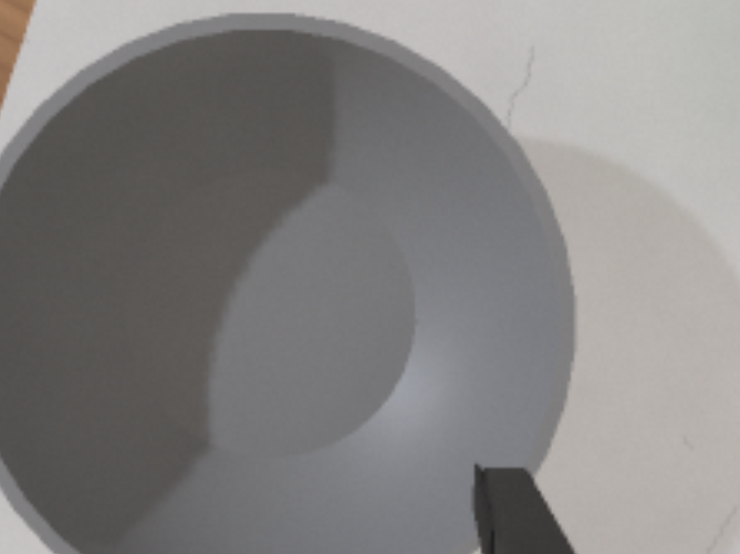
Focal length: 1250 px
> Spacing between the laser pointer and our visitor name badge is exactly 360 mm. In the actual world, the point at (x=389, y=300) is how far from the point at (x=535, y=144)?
45 mm
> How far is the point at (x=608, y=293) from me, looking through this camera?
263 mm
